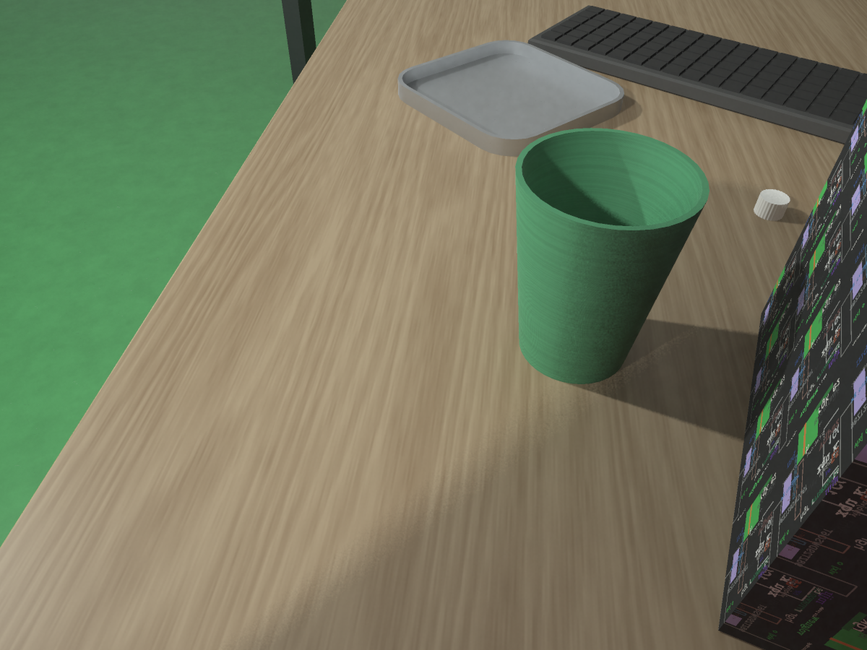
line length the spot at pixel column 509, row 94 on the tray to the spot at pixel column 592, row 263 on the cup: 368 mm
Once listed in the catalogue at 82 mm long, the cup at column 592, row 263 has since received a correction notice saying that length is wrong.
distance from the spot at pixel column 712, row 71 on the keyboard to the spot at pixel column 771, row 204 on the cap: 217 mm
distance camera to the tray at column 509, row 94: 610 mm
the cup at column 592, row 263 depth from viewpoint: 292 mm
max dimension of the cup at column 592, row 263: 129 mm
